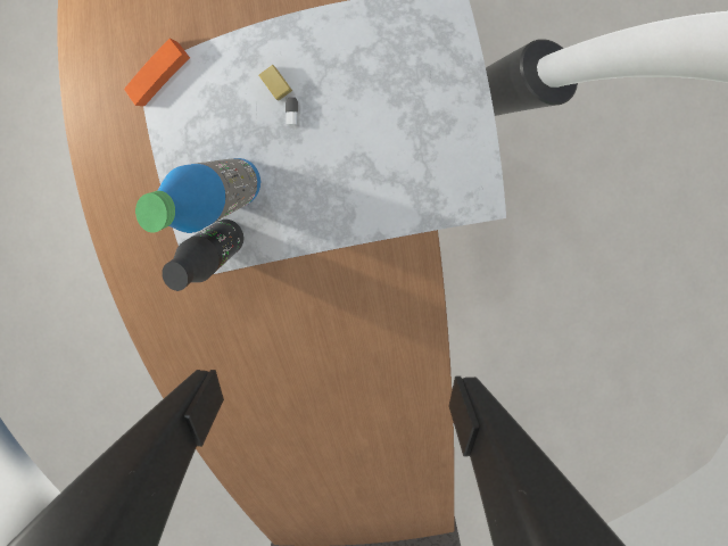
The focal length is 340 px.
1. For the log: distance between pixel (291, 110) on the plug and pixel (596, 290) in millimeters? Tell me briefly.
Roughly 1691 millimetres in a straight line.
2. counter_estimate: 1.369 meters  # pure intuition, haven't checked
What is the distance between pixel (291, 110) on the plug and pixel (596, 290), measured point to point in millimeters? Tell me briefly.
roughly 1691 millimetres
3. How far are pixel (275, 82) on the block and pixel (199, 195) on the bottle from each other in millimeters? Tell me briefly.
Close to 182 millimetres.
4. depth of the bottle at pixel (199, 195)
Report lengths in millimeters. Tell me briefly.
Approximately 251 millimetres.
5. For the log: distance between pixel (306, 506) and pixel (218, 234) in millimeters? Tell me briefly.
They're about 657 millimetres apart.
